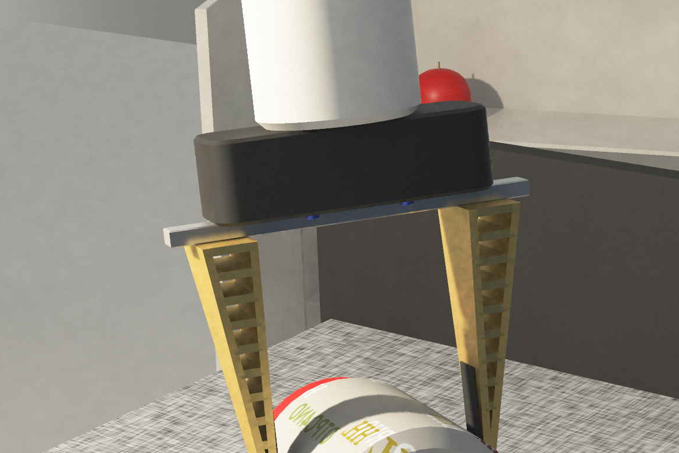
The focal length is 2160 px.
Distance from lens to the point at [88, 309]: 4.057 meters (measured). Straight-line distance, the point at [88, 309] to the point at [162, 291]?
0.16 meters.
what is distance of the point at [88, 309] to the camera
4.057 meters.
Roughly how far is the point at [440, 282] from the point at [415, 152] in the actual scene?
0.98 meters.
